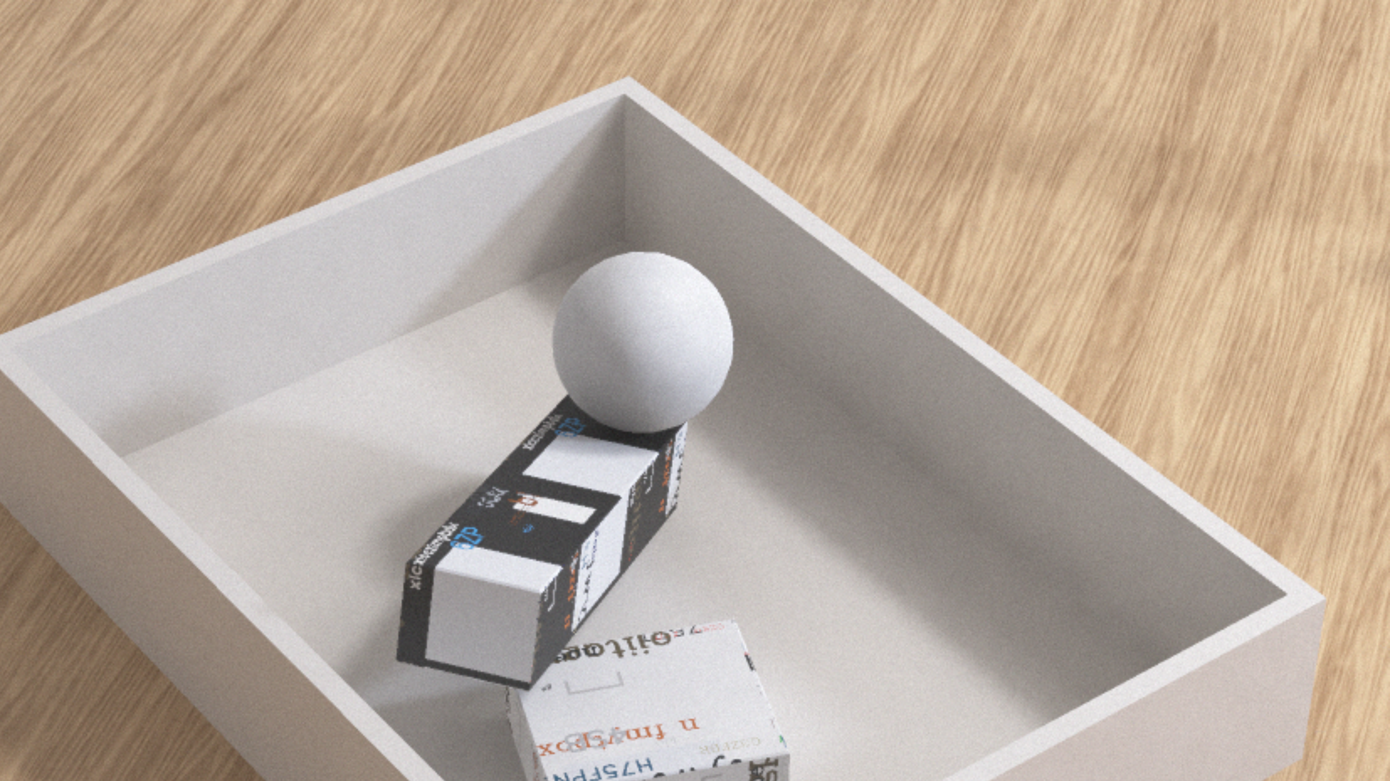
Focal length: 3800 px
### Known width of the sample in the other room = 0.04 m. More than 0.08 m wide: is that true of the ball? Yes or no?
no

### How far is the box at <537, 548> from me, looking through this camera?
1.3 m

